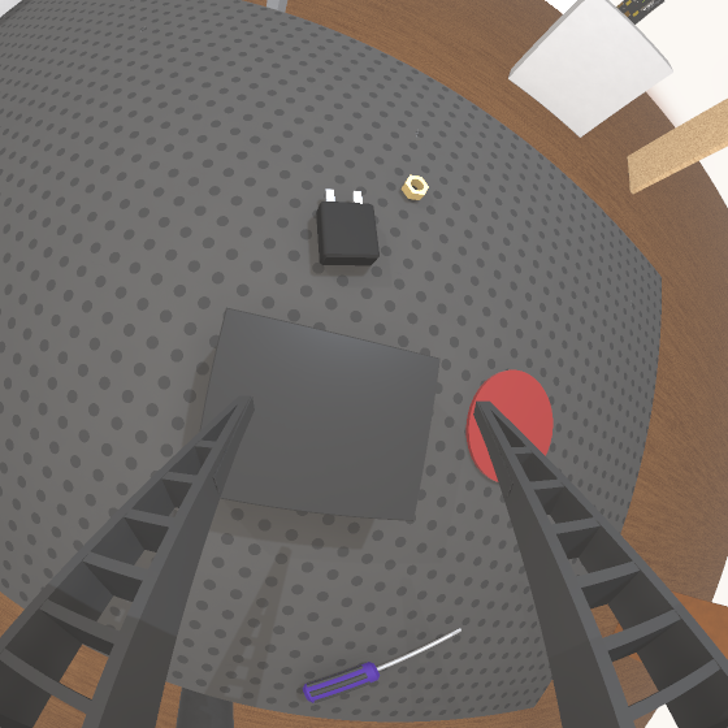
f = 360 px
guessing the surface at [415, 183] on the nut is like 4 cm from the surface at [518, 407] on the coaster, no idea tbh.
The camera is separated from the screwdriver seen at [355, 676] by 21 cm.
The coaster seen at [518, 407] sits 30 cm from the camera.
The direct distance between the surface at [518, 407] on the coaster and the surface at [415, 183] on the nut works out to 22 cm.
